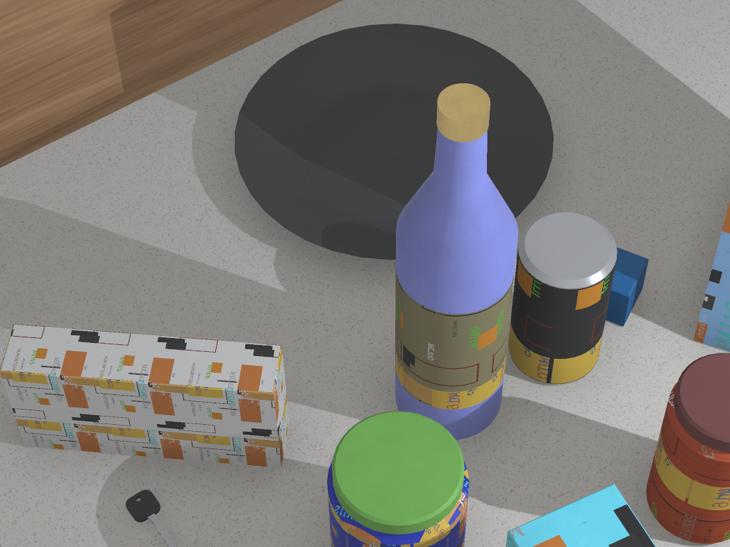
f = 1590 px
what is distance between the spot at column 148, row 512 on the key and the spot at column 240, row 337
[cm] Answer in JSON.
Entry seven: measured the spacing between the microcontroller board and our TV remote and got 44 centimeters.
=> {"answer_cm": 15.7}
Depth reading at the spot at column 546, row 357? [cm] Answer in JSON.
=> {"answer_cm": 111.3}
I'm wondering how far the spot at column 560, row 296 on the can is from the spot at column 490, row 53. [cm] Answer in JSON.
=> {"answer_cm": 32.8}
